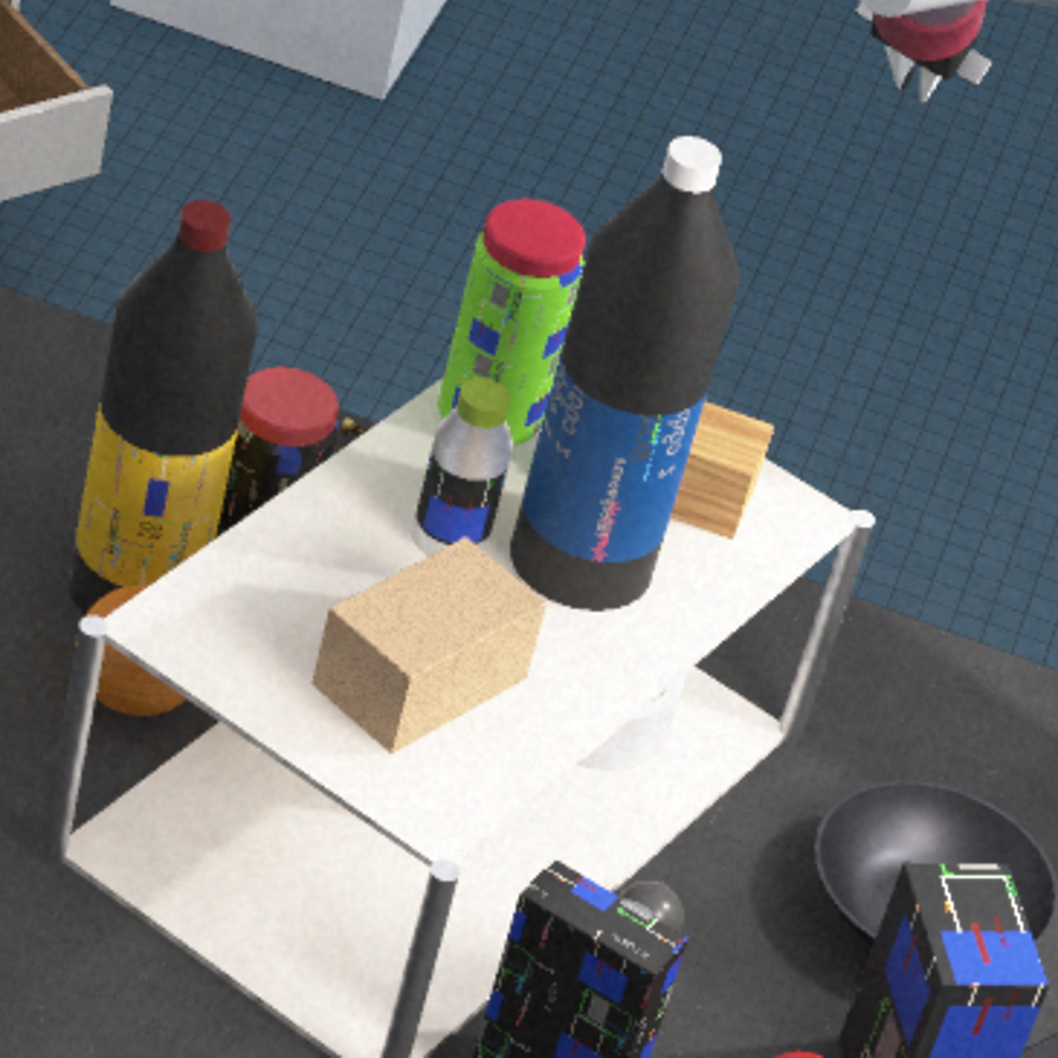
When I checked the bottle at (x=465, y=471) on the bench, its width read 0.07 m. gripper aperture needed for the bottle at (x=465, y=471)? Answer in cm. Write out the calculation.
Physical size ~ 7.0 cm (your figure)
No estimate is needed, so the answer is 7.0 cm.
